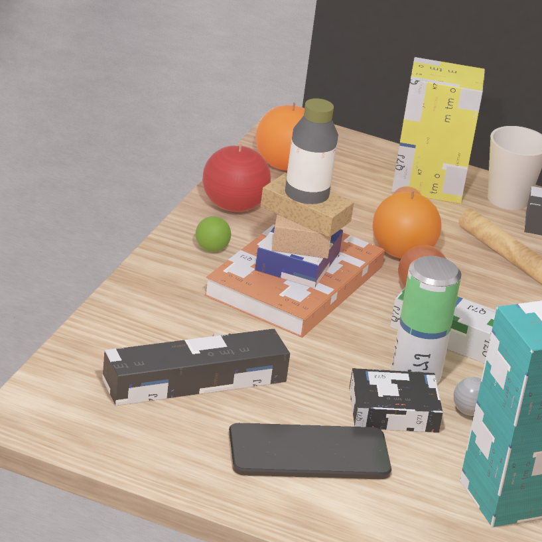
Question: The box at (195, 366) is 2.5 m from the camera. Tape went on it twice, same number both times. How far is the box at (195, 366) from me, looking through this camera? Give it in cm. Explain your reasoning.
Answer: Depth = 250.0 cm (as stated)
No estimate is needed, so the answer is 250.0 cm.
